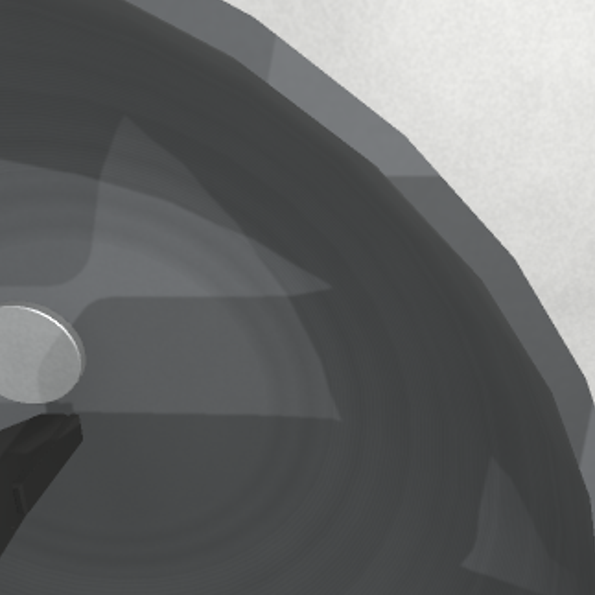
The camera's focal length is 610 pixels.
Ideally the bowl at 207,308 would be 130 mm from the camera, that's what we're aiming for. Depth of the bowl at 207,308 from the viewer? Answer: About 99 mm
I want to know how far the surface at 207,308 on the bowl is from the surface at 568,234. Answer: About 58 mm
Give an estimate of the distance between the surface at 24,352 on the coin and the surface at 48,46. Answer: About 54 mm
